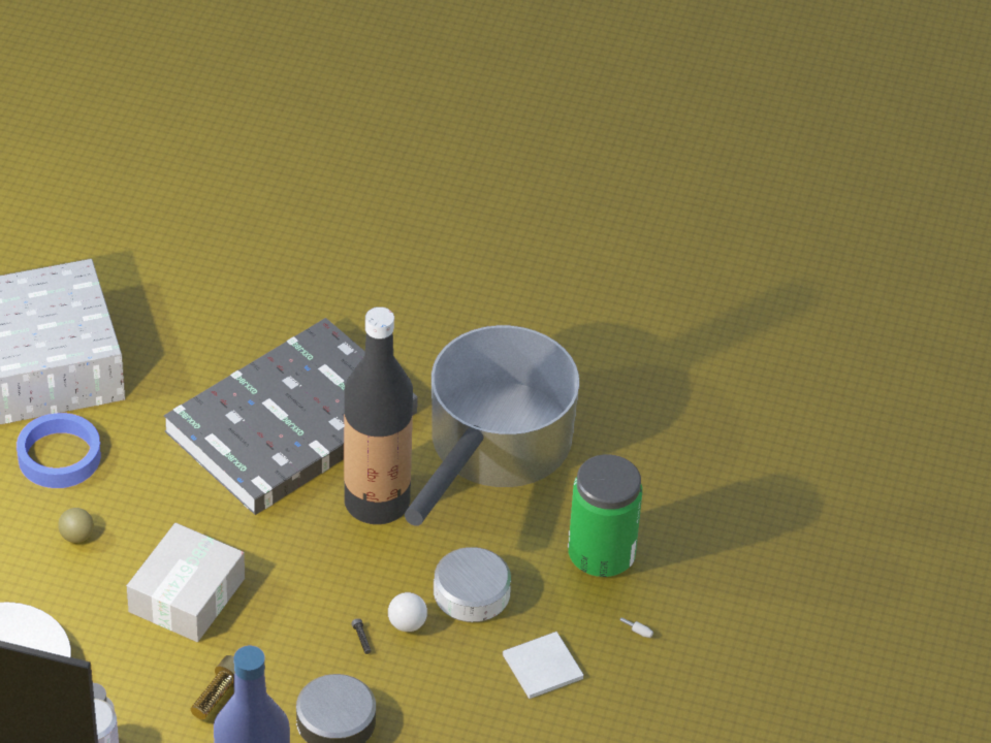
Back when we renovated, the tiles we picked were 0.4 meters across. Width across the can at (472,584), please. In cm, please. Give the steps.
Depth ≈ 341.8 cm
Edge pixels: (435, 584), (510, 584)
Apparent size = 510 − 435 = 75 px
Focal length ≈ 3090 px
Actual size = depth × apparent size / focal length = 341.8 × 75 / 3090 = 8.3 cm
